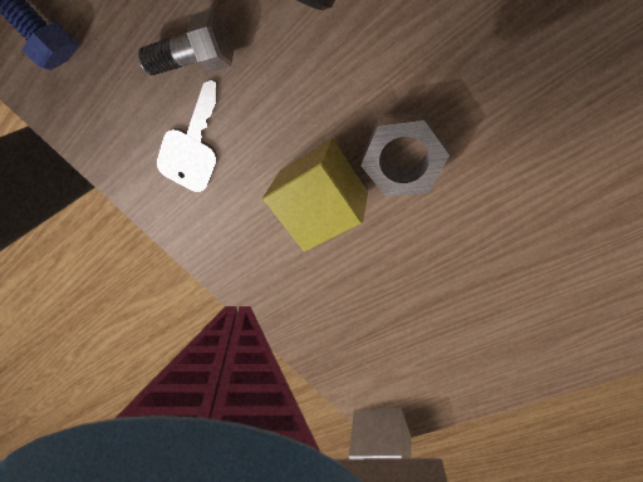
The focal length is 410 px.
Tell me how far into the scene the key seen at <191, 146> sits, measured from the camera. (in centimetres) Approximately 20.1 cm.
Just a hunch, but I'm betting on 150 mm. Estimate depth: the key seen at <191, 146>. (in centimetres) Approximately 20.1 cm.
